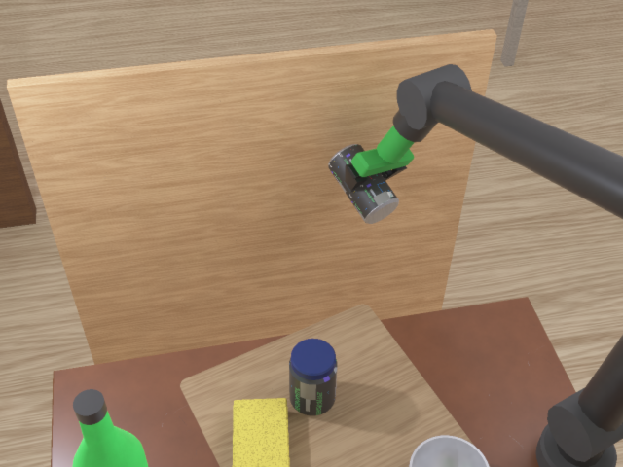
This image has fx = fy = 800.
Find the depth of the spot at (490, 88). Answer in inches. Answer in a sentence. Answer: The distance between the lens and the spot at (490, 88) is 109.6 inches.
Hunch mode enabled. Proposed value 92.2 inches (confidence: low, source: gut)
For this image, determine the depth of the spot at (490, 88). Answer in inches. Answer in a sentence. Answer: The camera depth at the spot at (490, 88) is 109.6 inches.
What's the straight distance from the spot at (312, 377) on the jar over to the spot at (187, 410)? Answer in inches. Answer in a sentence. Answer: A straight line from the spot at (312, 377) on the jar to the spot at (187, 410) would be 7.9 inches long.
